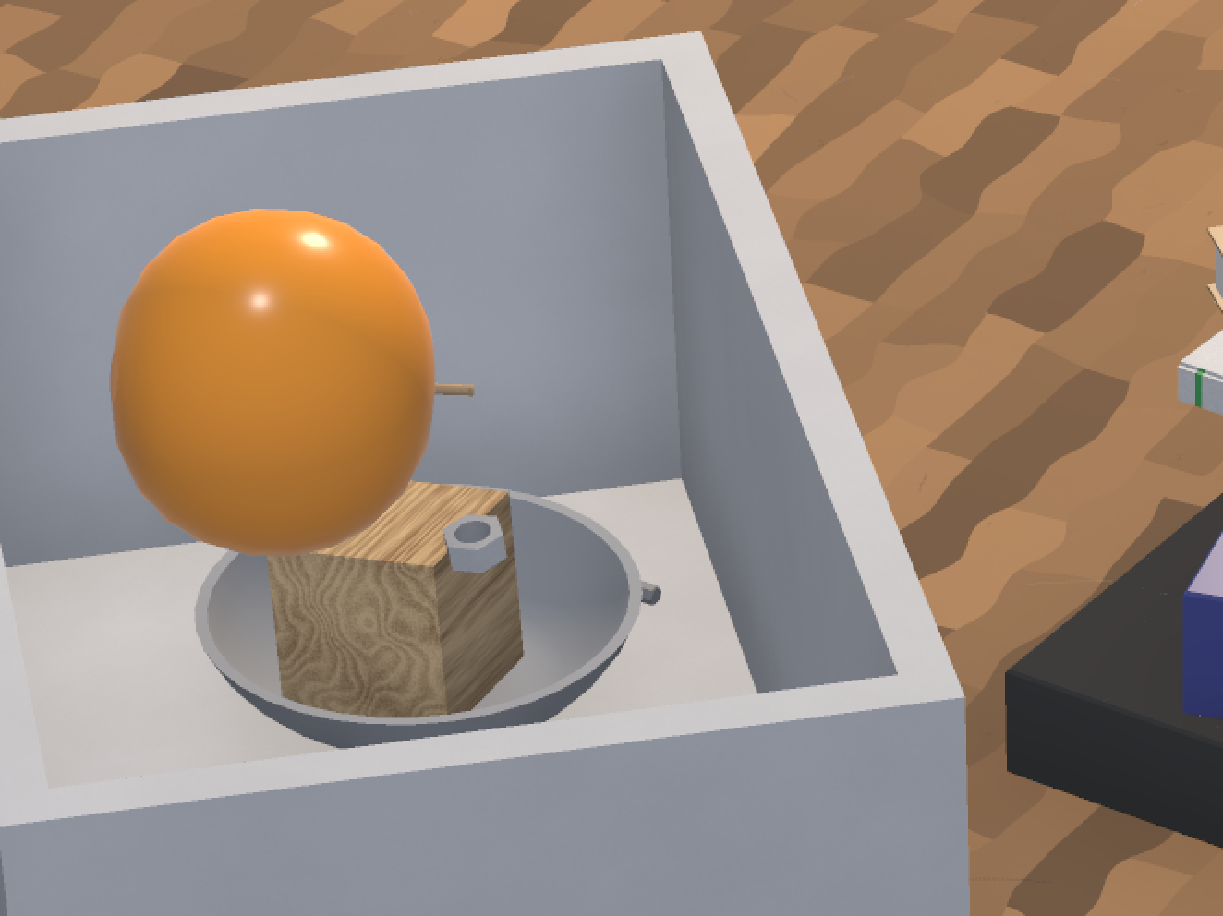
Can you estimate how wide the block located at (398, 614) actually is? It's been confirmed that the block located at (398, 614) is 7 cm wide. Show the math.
Physical size = 7.0 cm, as given
So the width is 7.0 cm.
